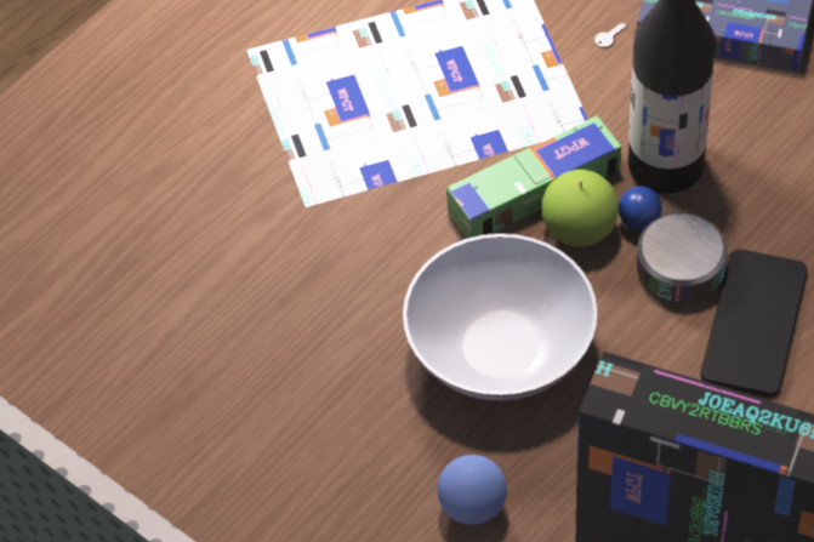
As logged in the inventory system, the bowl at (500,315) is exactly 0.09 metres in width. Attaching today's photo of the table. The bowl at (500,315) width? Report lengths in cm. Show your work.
Physical size = 9.0 cm, as given
There's nothing to calculate: the width is 9.0 cm.
